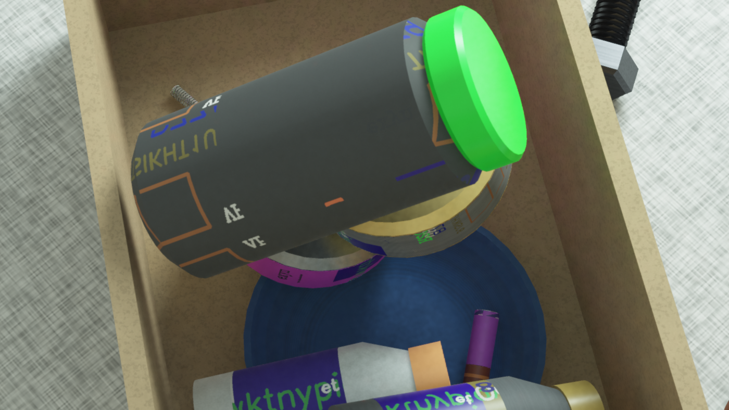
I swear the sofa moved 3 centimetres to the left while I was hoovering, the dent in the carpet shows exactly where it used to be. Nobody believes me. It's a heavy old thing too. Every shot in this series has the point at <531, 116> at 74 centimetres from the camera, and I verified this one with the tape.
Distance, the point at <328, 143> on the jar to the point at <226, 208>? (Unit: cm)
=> 5 centimetres
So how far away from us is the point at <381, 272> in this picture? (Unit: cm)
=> 72 centimetres
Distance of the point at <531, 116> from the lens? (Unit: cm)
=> 74 centimetres
